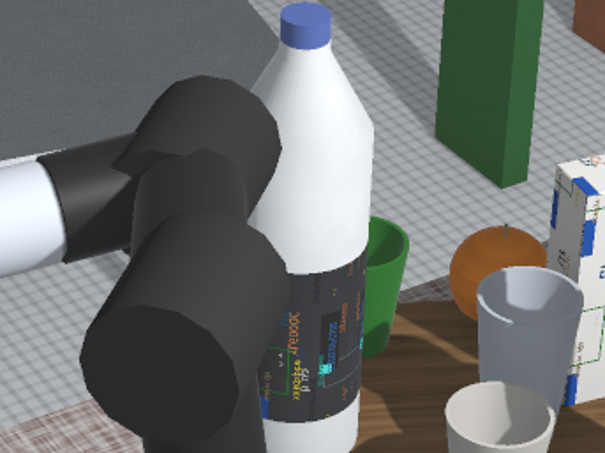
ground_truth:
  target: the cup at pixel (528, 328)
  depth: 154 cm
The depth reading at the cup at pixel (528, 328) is 154 cm.
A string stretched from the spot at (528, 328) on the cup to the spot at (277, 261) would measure 55 cm.
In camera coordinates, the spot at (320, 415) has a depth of 156 cm.
